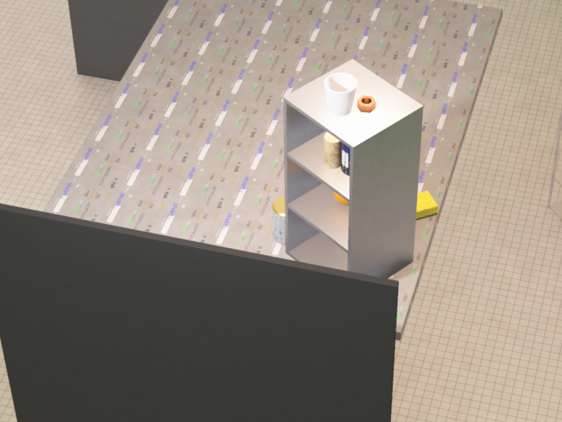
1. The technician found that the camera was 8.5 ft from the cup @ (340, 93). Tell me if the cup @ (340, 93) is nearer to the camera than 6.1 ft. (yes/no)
No.
